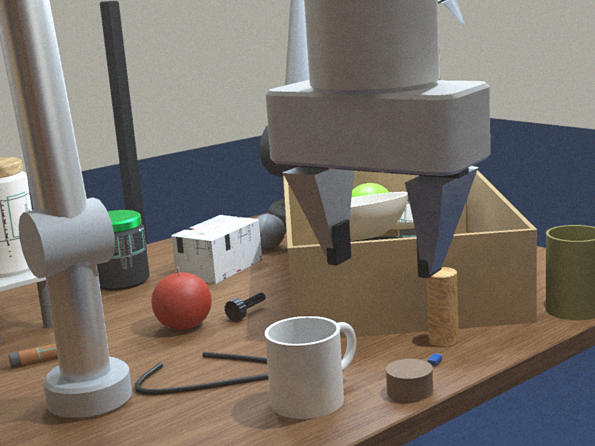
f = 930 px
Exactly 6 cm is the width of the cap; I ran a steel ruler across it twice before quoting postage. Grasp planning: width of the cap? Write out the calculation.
Physical size = 6.0 cm (from the question)
There's nothing to calculate: the width is 6.0 cm.
